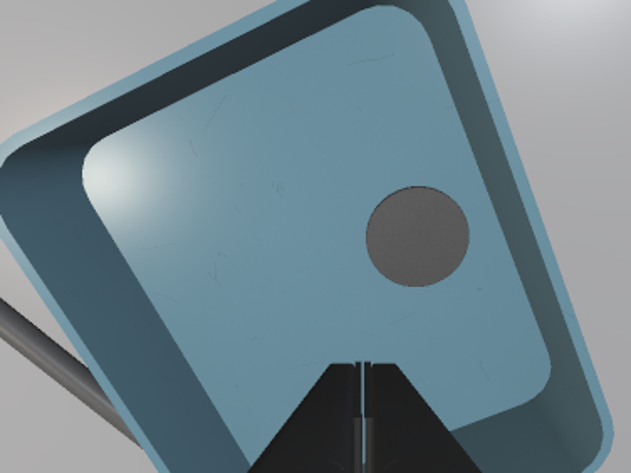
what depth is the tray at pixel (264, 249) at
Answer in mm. 112 mm
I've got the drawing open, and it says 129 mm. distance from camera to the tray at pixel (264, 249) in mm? 129 mm
